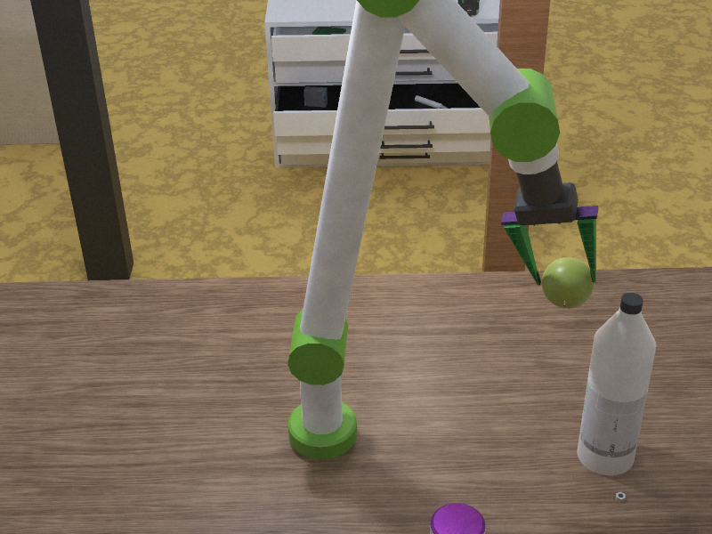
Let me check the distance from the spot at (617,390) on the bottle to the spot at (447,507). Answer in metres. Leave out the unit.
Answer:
0.31
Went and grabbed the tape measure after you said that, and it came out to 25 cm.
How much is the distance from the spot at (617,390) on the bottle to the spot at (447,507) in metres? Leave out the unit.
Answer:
0.25
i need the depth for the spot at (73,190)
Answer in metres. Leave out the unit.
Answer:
2.42
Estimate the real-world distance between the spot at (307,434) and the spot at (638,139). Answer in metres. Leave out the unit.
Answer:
1.96
